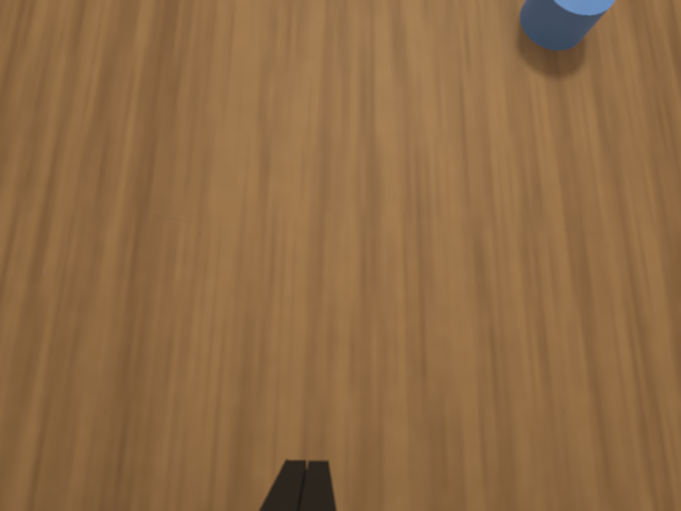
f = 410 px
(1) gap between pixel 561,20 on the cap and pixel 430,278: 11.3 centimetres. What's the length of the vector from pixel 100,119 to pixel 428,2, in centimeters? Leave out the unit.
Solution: 14
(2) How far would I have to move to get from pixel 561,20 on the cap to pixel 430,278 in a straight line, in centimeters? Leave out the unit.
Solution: 11.3
